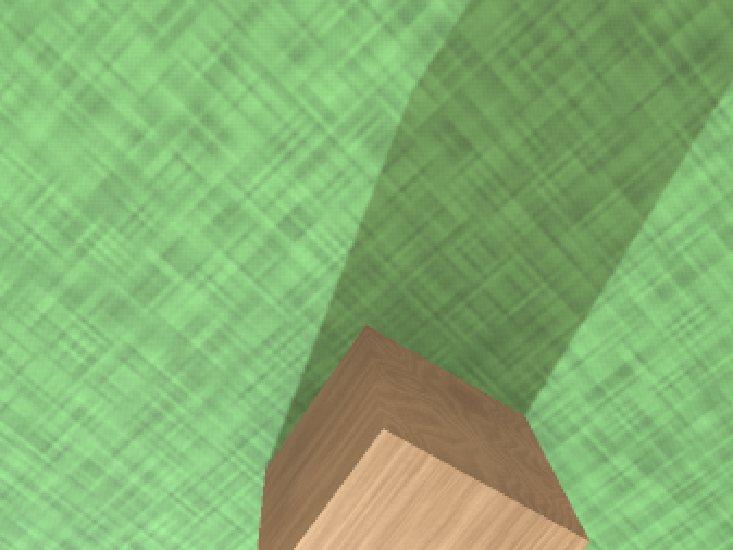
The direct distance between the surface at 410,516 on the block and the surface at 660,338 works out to 0.091m.
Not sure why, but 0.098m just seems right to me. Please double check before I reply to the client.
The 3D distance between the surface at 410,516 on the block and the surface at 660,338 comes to 0.091m.
